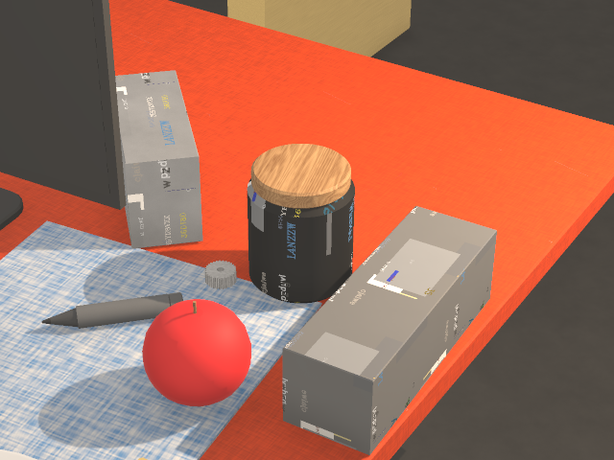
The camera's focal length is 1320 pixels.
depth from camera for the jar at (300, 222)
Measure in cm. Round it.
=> 106
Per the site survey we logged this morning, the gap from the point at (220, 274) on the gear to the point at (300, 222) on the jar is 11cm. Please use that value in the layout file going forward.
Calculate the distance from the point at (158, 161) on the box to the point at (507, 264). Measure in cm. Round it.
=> 33
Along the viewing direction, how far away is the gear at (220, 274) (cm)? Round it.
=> 117
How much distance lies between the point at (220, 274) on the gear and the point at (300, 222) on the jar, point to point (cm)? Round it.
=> 11
